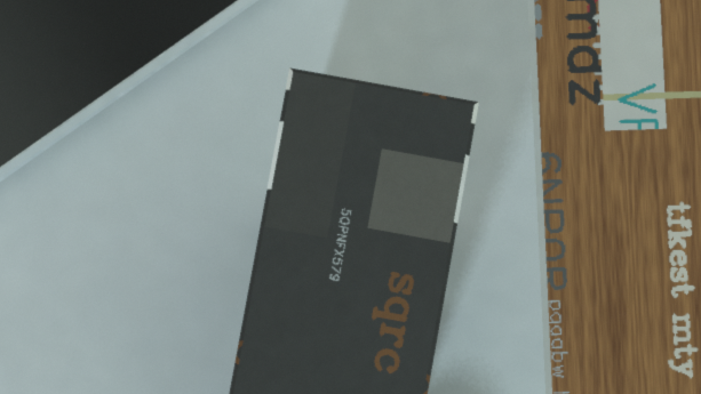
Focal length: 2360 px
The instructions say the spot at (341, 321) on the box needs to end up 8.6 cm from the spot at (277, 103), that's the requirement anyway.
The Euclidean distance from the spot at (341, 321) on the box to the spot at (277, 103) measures 19.2 cm.
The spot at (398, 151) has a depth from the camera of 44.4 cm.
